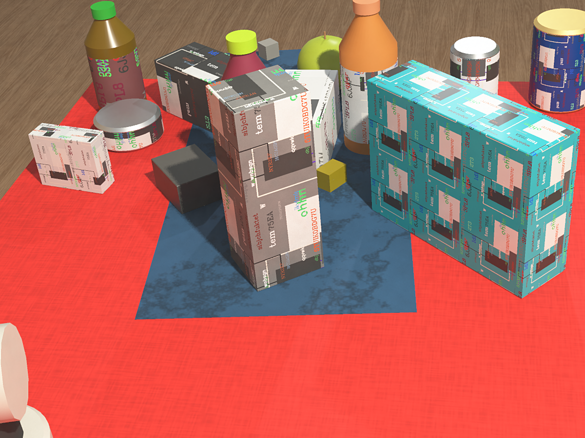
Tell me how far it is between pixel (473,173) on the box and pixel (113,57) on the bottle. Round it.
~21 inches

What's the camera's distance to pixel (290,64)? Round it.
Estimated at 52 inches.

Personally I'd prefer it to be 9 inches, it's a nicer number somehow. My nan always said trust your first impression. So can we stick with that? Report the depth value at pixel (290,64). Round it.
Roughly 52 inches.

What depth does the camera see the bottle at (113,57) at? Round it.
Looks like 46 inches.

